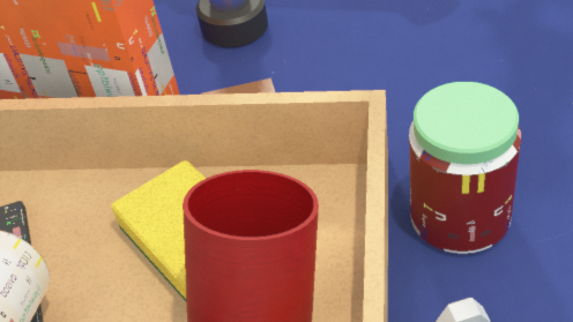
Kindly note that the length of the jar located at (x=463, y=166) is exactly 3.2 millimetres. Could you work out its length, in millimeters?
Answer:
I think there's been a mix-up: it looks like 130 millimetres, not 3.2 millimetres.
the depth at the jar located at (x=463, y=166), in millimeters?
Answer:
563 millimetres
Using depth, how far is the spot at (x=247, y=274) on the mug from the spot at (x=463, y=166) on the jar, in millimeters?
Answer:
171 millimetres
